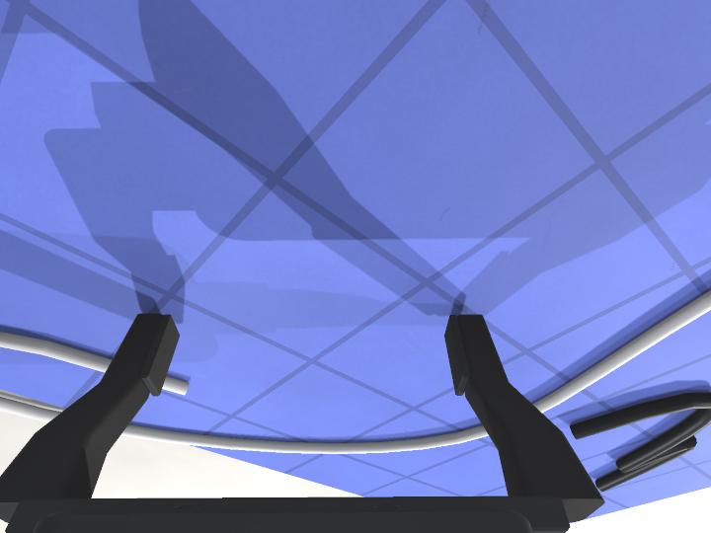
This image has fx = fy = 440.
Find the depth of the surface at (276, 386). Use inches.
Looks like 6.1 in.
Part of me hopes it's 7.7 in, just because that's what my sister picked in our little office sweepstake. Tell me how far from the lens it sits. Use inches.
The depth is 6.1 in.
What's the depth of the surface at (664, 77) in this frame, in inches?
Maybe 3.2 in.
